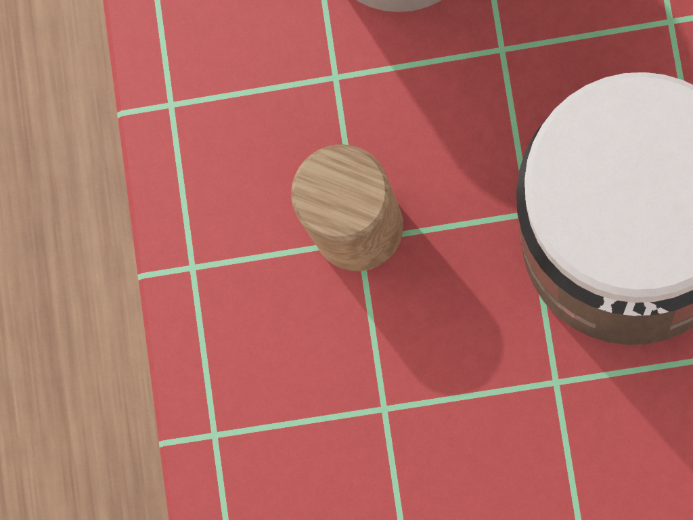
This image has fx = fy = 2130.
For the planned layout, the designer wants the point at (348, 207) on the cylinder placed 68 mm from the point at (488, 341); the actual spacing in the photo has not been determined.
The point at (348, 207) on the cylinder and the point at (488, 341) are 83 mm apart.
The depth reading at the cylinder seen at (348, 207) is 687 mm.
